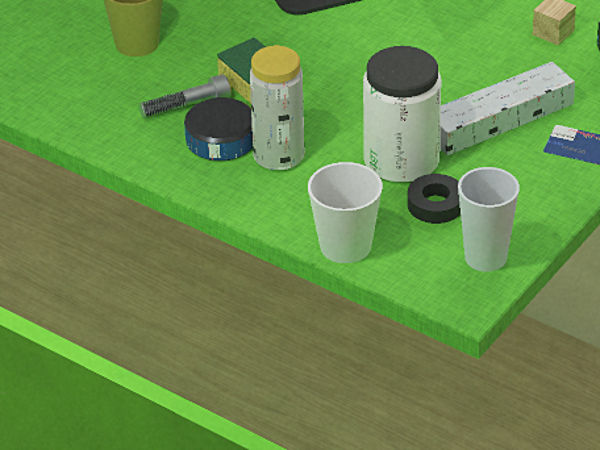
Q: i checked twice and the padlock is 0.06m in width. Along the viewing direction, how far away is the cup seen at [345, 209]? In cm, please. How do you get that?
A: Physical span ≈ 7.0 cm
Edges: (313, 212), (376, 212)
Span in the image = 376 - 313 = 63 px
Focal length ≈ 2380 px
Distance = focal length * physical span / span in the image = 2380 * 7.0 / 63 = 264.4 cm
